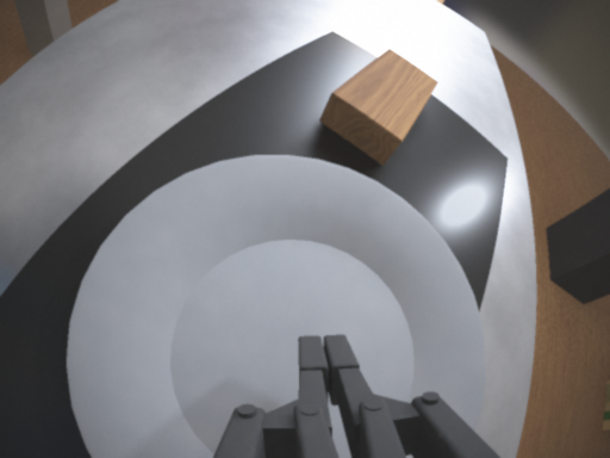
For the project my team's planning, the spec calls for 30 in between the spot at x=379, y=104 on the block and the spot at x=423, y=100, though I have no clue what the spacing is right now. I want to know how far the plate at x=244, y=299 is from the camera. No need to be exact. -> Somewhere near 5 in.
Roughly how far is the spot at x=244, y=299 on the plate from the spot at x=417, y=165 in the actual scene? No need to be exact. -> ~6 in
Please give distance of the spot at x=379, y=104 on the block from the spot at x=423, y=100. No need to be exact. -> That's roughly 2 in.
